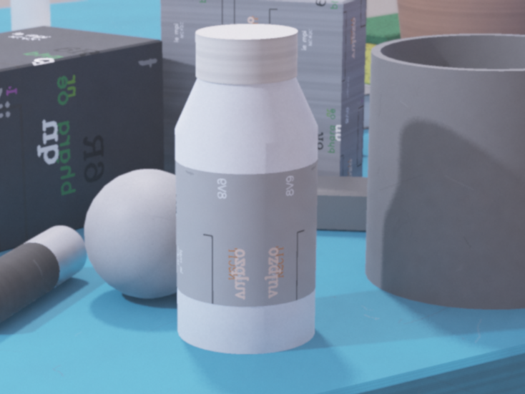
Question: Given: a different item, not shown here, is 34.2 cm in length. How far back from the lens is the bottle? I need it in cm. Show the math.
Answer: Real span ≈ 9.8 cm
Endpoints: (246, 24), (246, 353)
Span in pixels = 353 − 24 = 329 px
Focal length ≈ 1520 px
Distance = focal length × real span ÷ span in pixels = 1520 × 9.8 ÷ 329 = 45.3 cm
